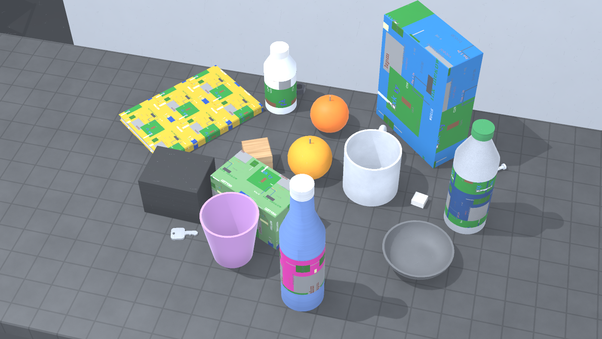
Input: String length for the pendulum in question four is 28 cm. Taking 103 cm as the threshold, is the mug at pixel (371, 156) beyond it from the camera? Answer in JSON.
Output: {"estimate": true}
